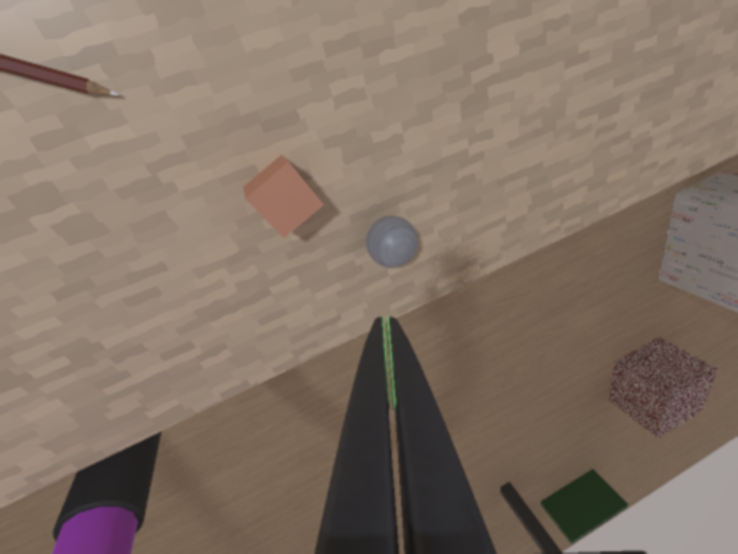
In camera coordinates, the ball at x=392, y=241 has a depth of 35 cm.
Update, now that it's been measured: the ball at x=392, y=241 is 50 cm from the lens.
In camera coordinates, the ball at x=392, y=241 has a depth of 50 cm.
